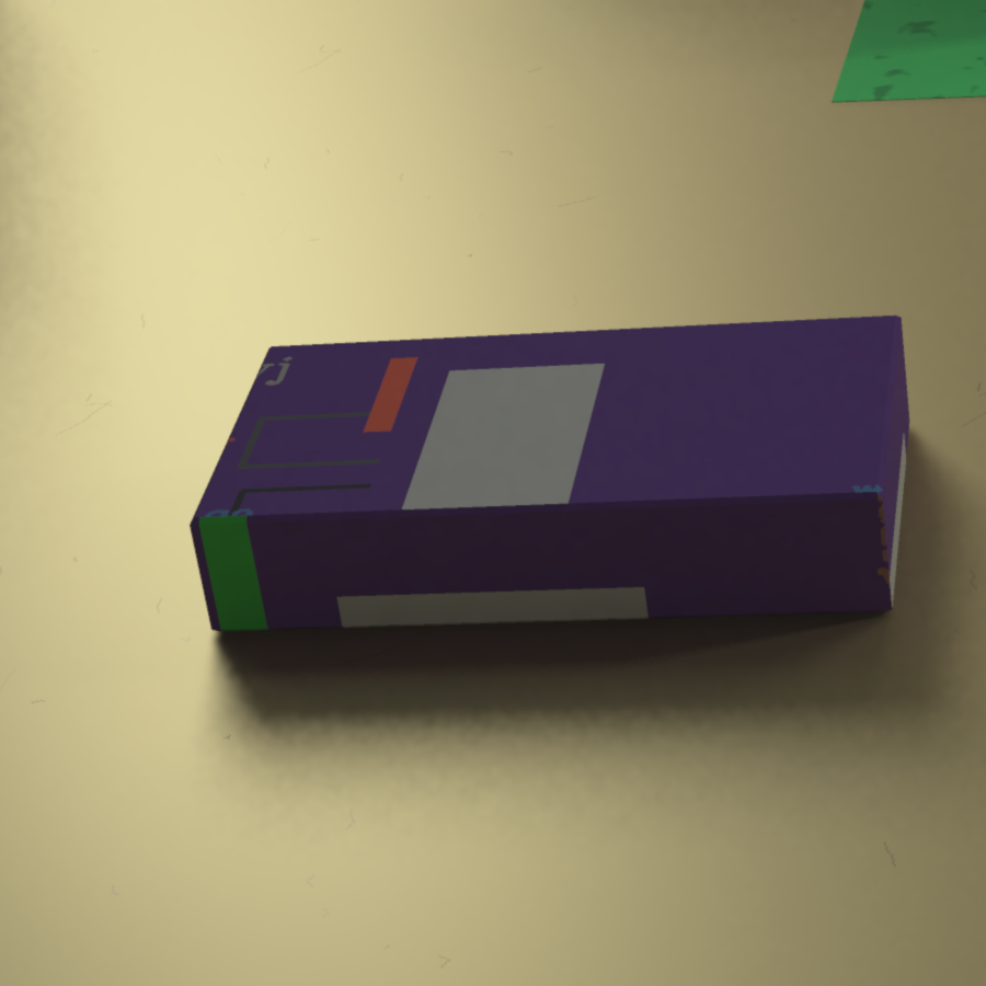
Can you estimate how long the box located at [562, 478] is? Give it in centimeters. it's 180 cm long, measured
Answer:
Roughly 10.6 cm. The 180 cm figure must have the wrong number or unit.
